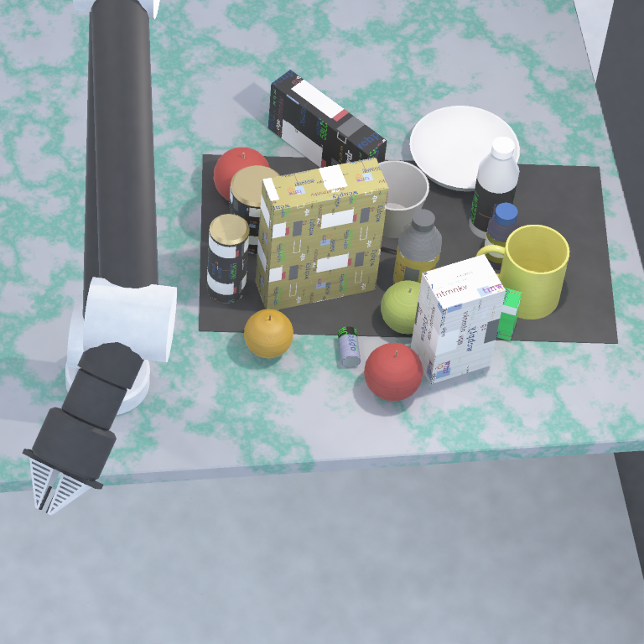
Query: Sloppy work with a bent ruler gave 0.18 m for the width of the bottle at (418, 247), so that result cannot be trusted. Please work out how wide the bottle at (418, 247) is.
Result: 0.06 m
